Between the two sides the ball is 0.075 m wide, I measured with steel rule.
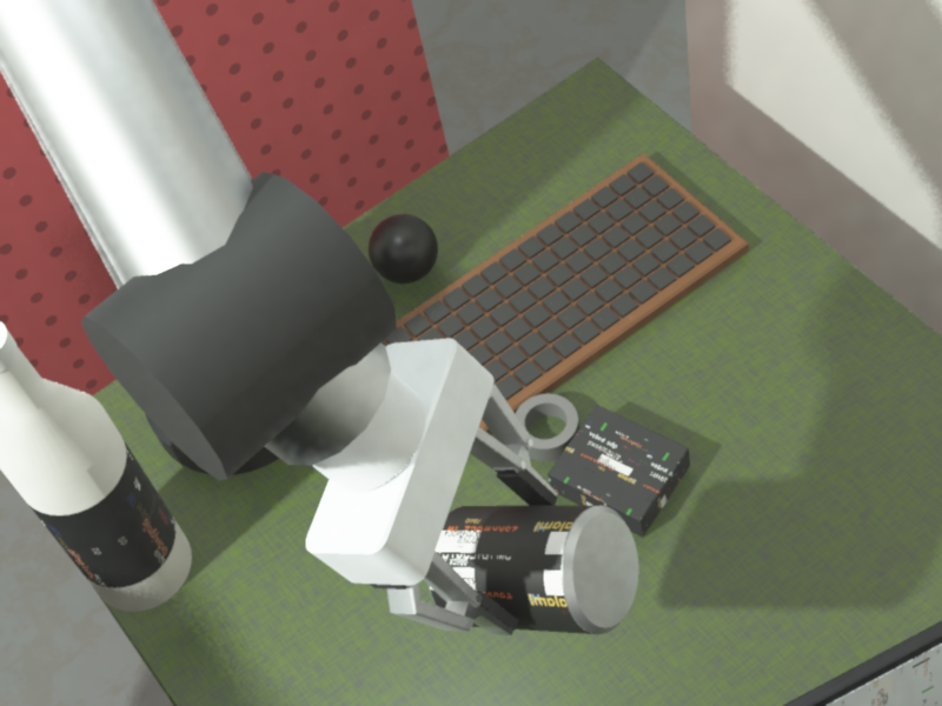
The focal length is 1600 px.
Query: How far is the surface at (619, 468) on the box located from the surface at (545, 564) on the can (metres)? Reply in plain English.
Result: Straight line: 0.356 metres.
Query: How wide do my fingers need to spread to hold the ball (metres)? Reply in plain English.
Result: 0.075 metres wide.
